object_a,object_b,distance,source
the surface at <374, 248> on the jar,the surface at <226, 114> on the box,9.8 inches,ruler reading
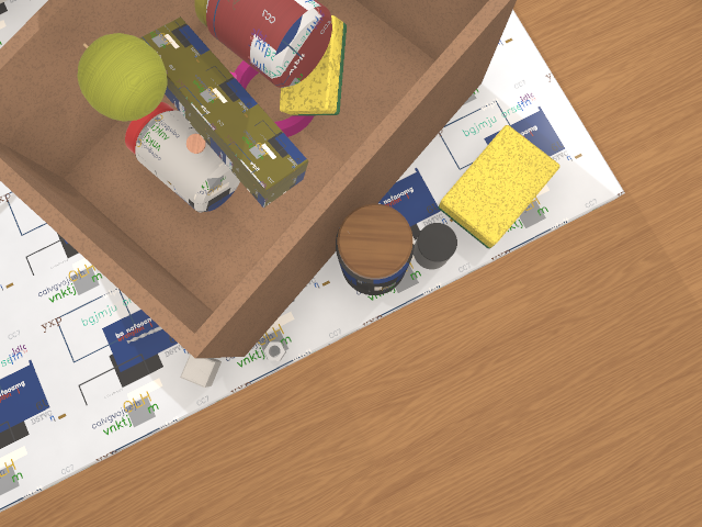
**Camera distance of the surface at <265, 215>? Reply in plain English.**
The camera is 32.1 inches from the surface at <265, 215>.

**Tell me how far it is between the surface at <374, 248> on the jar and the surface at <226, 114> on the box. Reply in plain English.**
9.8 inches, going by the figure you gave.

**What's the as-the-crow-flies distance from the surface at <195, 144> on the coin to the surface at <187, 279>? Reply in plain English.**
Straight line: 7.7 inches.

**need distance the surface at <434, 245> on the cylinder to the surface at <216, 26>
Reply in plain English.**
It comes to 15.2 inches.

